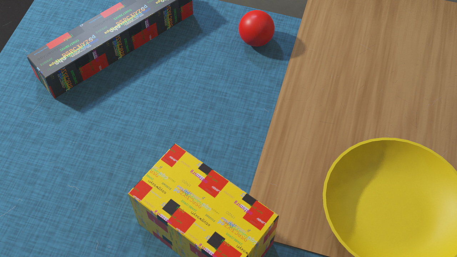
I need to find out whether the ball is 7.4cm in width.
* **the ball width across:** 4.2cm
